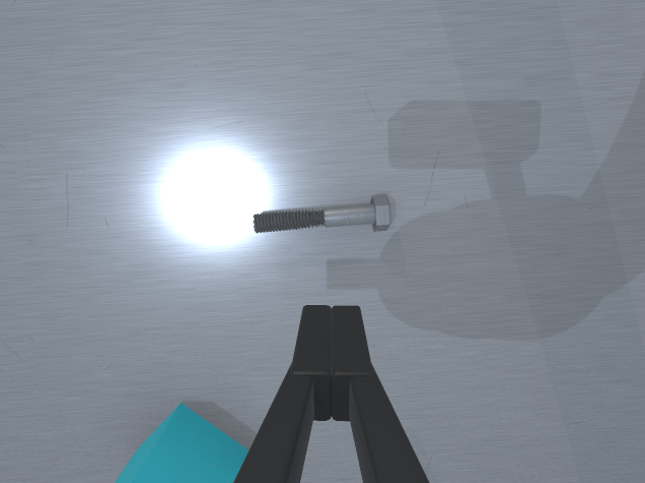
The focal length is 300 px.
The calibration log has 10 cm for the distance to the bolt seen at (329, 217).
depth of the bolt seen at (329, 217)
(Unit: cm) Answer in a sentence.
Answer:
No need to estimate: it's 10 cm.
